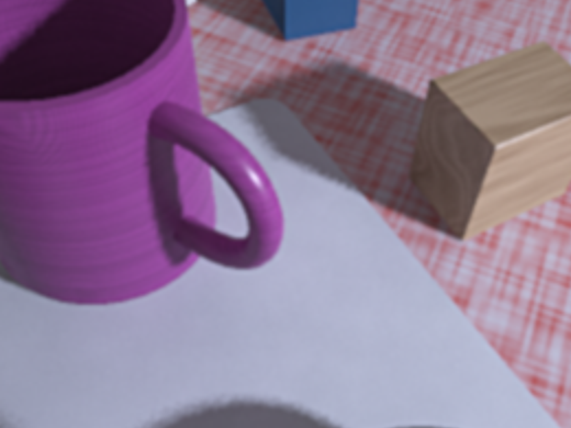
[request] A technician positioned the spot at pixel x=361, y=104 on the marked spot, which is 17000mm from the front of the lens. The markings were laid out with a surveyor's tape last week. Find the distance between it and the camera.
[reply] That 17000mm doesn't fit this picture. I'd estimate 283mm.
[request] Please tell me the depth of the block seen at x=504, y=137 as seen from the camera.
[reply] 202mm
